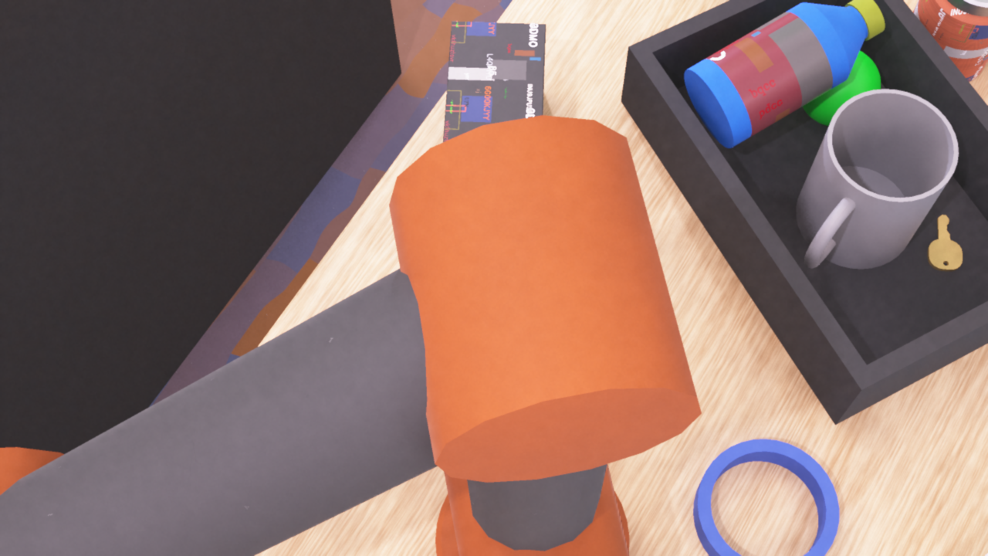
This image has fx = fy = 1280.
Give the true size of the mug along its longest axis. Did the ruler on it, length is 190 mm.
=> According to the information above, 190 mm.
